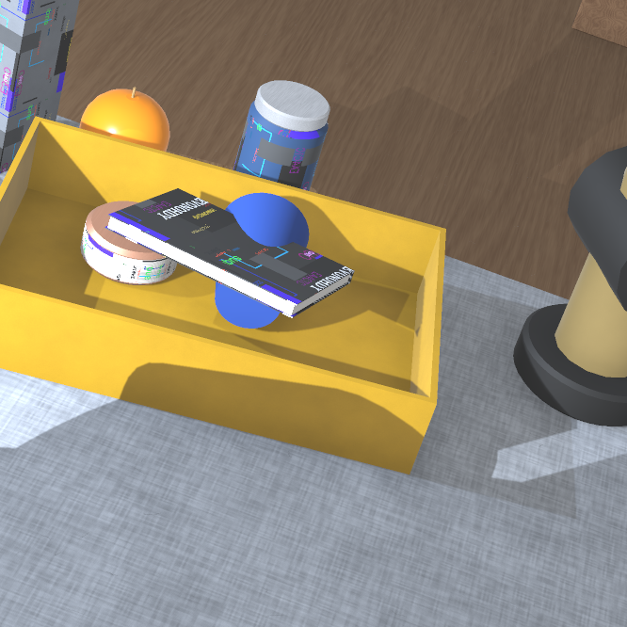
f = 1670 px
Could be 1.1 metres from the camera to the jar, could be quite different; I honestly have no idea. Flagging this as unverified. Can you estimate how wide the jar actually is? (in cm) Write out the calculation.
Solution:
Distance ≈ 151.4 cm
Edge pixels: (247, 121), (323, 142)
Size in the image = √((323 - 247)² + (142 - 121)²) = 79 px
True size = distance × size in the image / focal length = 151.4 × 79 / 1670 = 7.2 cm
